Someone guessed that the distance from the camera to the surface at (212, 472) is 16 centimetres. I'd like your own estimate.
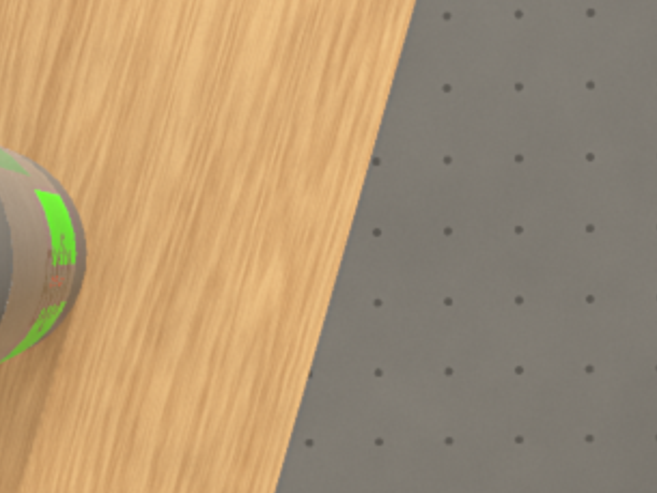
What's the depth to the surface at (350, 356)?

22.5 centimetres.

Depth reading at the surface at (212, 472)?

22.2 centimetres.

